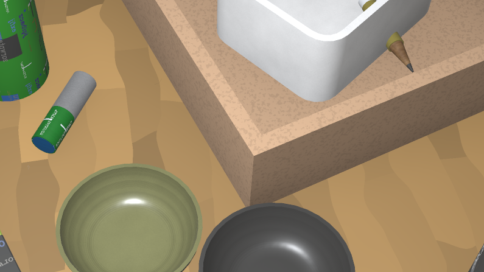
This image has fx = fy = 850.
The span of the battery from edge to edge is 0.02 m.
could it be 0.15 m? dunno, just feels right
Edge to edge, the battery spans 0.02 m.
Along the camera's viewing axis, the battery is 0.655 m out.
